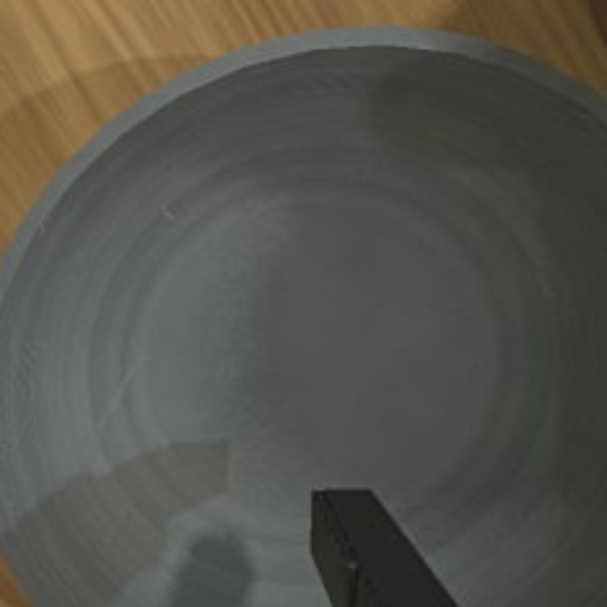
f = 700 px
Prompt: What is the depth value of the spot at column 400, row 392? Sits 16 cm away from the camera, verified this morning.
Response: 16 cm

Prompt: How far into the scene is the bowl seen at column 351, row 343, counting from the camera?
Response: 15.5 cm

